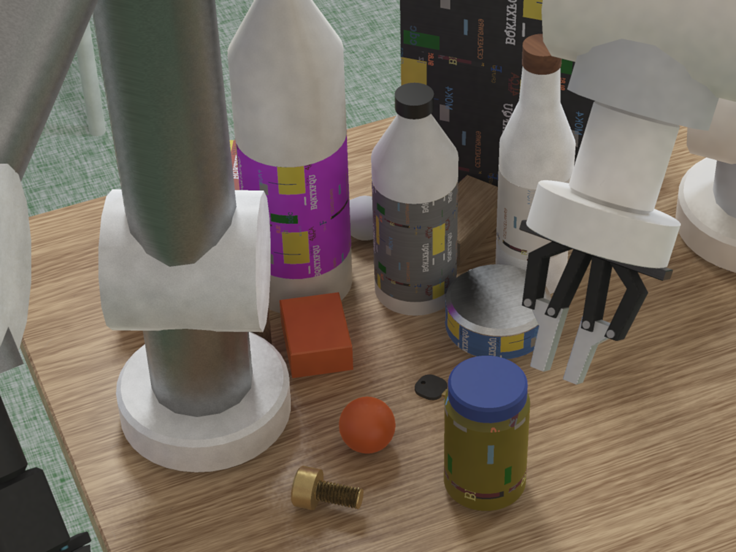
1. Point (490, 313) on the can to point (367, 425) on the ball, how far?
0.16 m
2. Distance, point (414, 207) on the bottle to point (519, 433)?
0.22 m
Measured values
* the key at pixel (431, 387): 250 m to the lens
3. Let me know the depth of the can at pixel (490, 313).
1.39 m
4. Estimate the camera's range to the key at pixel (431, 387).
Roughly 1.37 m. The 250 m figure must have the wrong number or unit.
